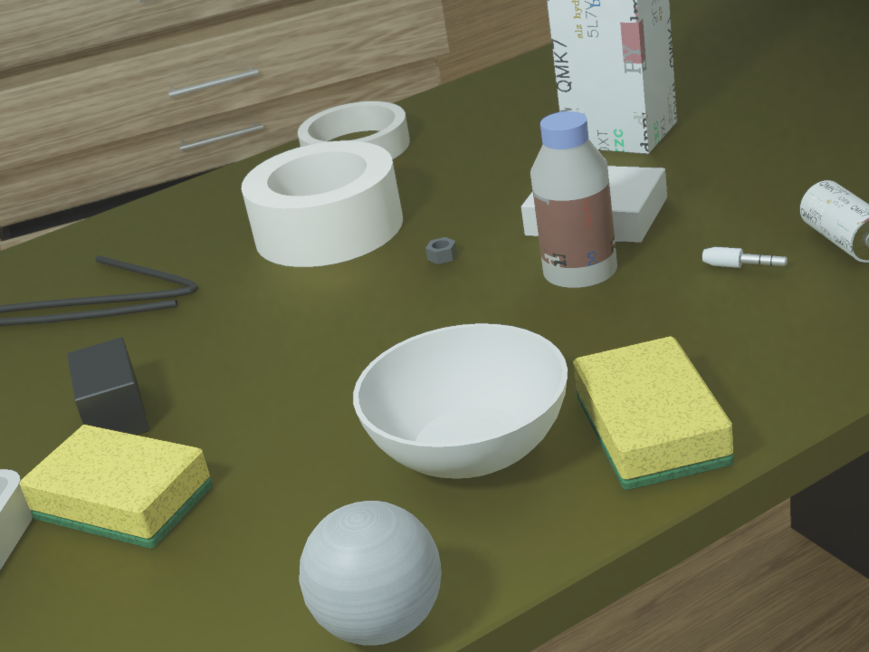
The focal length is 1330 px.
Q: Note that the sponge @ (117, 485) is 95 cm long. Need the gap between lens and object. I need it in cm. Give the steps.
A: 95 cm can't be right, so I'll go by the picture.
True size ≈ 9.5 cm
Endpoints: (35, 467), (195, 502)
Size in pixels = sqrt((195 - 35)^2 + (502 - 467)^2) = 164 px
Depth = focal length * true size / size in pixels = 1330 * 9.5 / 164 = 77.0 cm
